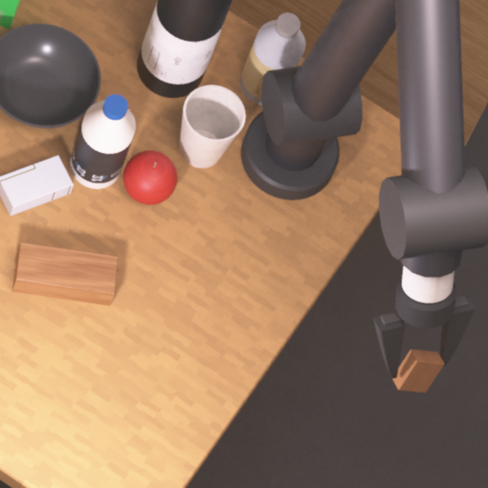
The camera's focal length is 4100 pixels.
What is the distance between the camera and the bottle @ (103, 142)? around 5.08 m
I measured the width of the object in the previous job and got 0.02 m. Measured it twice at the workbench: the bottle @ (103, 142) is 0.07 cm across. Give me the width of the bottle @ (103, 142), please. About 0.07 m, going by the photo. Is 0.07 cm a typo?
